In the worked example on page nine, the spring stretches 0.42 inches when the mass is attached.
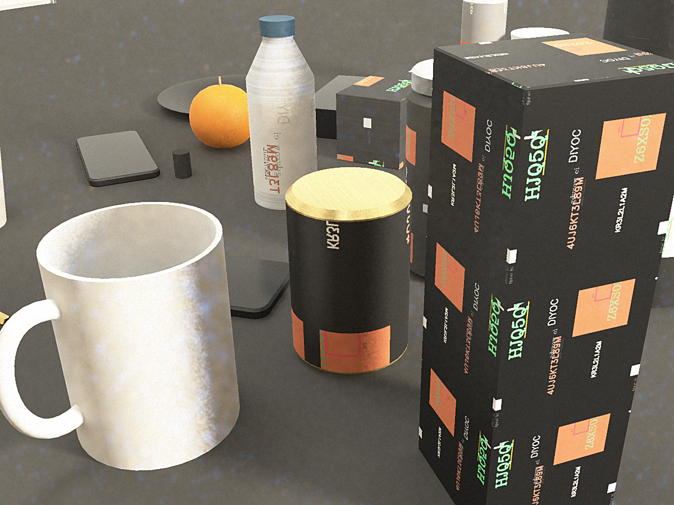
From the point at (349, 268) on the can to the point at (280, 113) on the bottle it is 10.3 inches.
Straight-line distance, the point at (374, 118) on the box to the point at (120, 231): 15.3 inches.
